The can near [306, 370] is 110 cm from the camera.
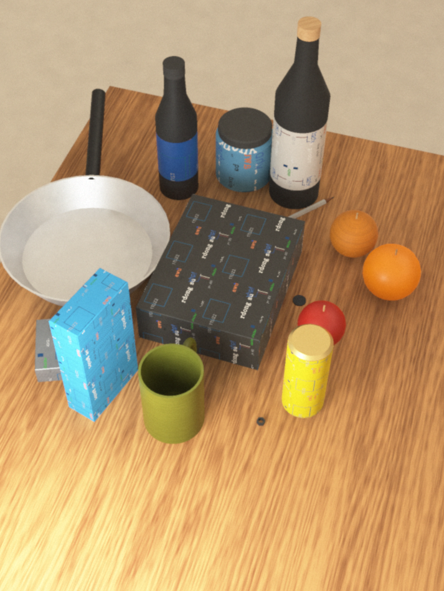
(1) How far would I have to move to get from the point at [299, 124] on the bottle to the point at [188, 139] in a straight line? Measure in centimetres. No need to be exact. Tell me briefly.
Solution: 17 cm
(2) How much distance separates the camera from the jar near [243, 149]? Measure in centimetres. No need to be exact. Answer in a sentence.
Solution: The depth is 138 cm.
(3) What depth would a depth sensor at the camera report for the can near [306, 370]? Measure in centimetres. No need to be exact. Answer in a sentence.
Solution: It's 110 cm away.
